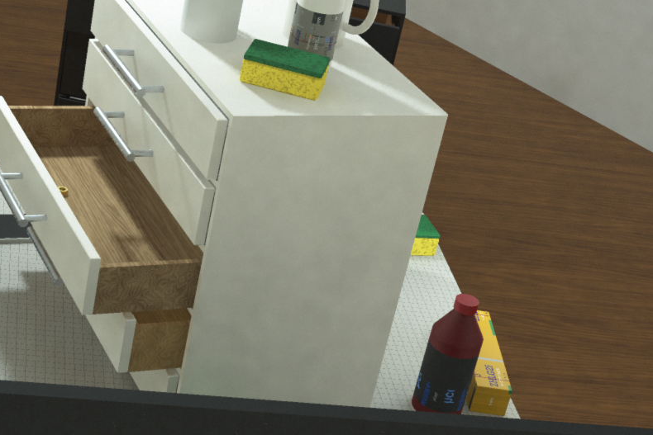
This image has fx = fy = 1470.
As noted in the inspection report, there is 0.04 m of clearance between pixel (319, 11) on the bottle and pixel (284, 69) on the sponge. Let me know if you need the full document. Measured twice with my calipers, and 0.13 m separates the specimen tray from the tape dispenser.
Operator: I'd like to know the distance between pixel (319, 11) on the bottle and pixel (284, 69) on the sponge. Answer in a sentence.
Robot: A string stretched from pixel (319, 11) on the bottle to pixel (284, 69) on the sponge would measure 0.04 m.
